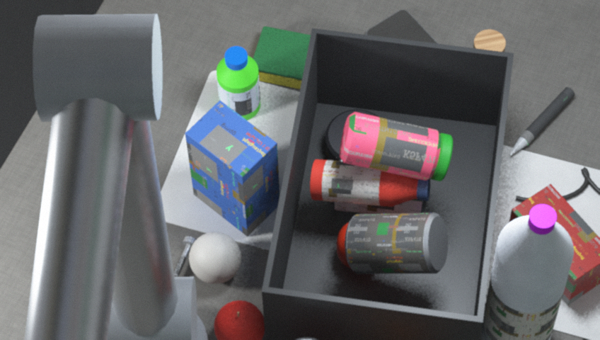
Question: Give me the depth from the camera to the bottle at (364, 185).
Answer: Around 2.07 m

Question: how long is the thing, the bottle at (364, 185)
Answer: Around 0.15 m

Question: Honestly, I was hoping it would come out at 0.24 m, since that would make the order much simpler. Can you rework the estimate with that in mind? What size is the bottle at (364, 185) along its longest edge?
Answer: Around 0.15 m

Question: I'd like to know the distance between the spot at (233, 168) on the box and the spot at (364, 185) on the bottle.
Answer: Around 0.17 m

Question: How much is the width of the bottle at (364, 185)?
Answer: Around 0.04 m

